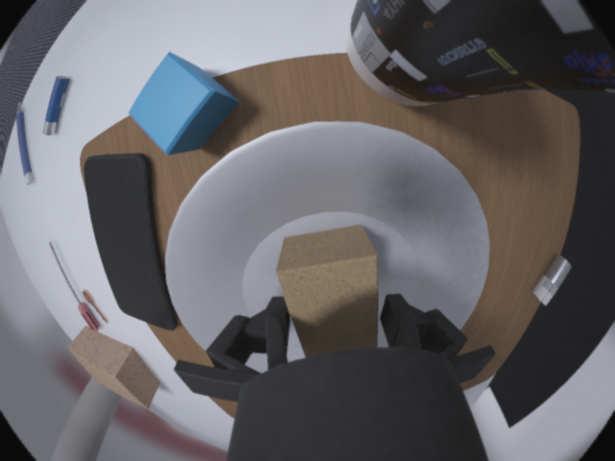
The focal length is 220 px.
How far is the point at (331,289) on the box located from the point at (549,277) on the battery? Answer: I get 23.6 cm.
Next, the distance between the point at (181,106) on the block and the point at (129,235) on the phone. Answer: About 10 cm.
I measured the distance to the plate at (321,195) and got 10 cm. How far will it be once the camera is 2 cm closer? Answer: That would be 8 cm.
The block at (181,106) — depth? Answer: 6.3 cm.
